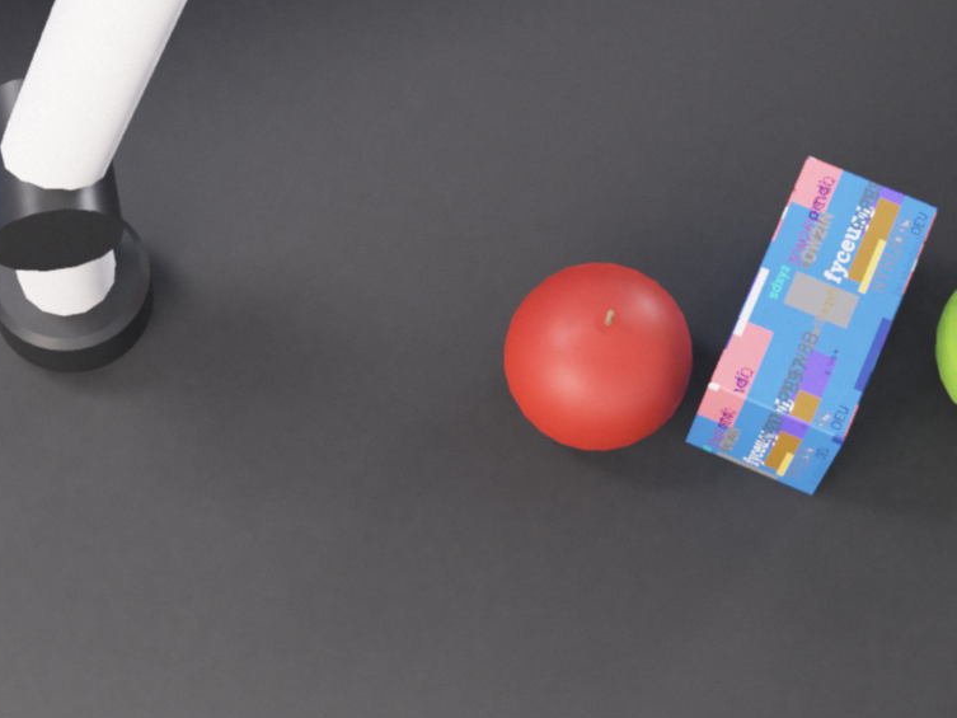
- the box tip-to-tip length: 14 cm.
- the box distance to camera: 103.7 cm.
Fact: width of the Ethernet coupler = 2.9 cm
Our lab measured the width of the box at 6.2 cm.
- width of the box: 6.2 cm.
